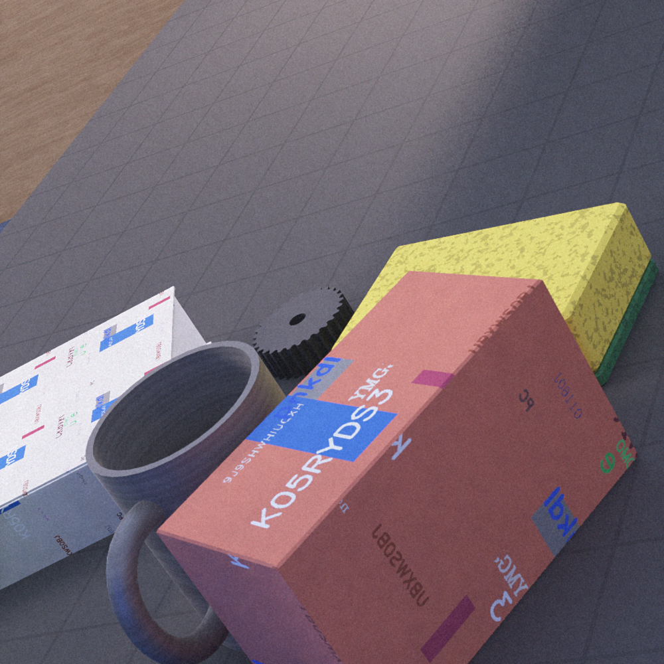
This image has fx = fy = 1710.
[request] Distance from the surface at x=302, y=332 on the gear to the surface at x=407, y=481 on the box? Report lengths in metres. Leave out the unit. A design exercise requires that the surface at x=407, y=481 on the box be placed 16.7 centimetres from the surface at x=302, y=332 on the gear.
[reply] 0.23
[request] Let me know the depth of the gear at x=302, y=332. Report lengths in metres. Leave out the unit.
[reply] 0.728
